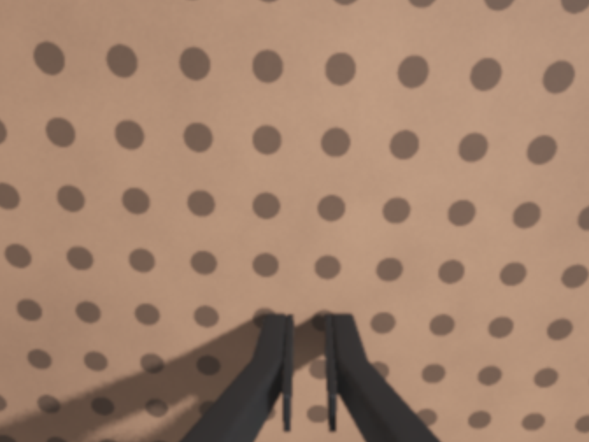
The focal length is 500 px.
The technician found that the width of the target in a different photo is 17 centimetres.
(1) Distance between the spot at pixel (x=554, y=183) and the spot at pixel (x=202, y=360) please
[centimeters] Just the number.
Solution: 11.5
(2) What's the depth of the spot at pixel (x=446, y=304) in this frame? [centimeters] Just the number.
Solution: 14.8
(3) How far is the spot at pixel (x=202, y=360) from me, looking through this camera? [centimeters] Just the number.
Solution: 15.7
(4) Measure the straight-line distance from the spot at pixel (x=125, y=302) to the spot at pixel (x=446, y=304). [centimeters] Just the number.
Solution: 9.7
